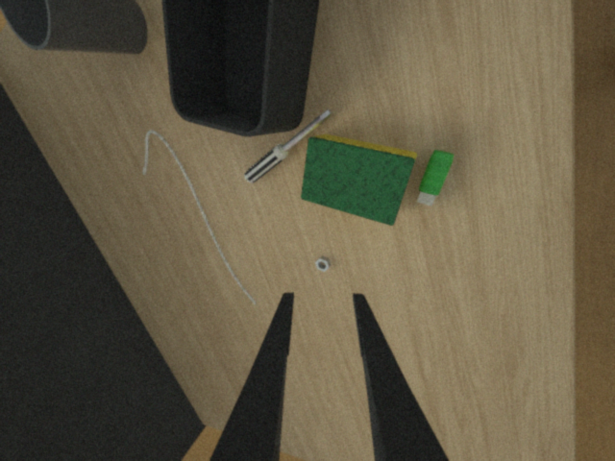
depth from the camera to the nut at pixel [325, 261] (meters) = 0.308
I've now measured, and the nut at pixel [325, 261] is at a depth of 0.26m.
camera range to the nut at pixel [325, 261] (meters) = 0.26
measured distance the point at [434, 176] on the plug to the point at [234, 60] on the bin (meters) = 0.193
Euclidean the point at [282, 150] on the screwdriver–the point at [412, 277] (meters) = 0.165
